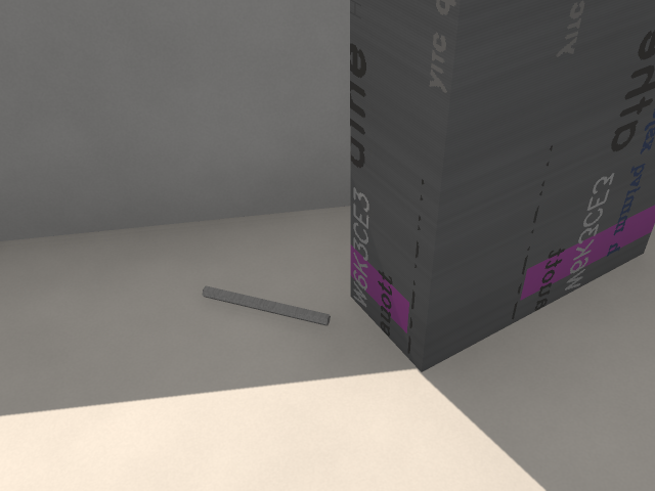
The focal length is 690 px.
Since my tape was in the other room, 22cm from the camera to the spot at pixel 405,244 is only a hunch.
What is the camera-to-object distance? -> The spot at pixel 405,244 sits about 17.9cm away.
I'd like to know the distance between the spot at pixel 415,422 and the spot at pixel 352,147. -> It's about 7.6cm.
